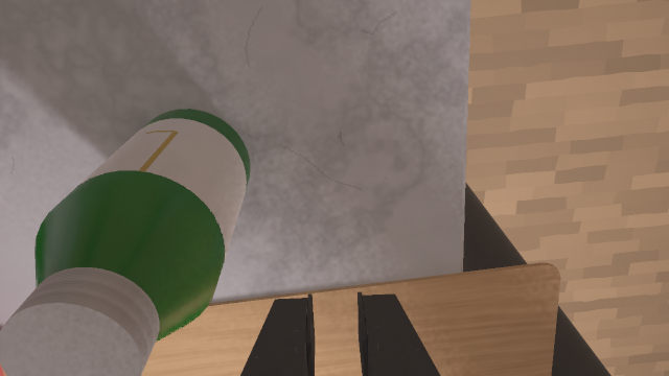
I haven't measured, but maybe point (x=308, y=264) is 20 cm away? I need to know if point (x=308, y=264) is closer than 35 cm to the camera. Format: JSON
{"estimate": true}
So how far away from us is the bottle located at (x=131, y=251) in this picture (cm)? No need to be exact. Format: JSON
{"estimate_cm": 12}
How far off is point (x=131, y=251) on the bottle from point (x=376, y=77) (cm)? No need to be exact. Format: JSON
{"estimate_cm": 12}
